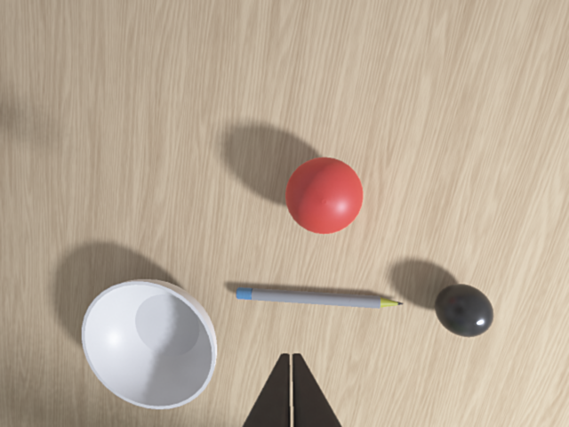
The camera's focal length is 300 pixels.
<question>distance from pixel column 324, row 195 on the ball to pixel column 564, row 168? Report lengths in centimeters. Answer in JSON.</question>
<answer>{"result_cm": 18.9}</answer>
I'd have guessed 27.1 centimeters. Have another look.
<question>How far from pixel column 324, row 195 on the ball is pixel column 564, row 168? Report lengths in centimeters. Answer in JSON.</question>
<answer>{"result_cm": 18.9}</answer>
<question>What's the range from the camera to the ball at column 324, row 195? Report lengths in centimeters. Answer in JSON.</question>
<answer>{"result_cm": 19.5}</answer>
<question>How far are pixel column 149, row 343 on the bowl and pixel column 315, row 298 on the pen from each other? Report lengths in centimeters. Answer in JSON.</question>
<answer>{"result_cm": 17.1}</answer>
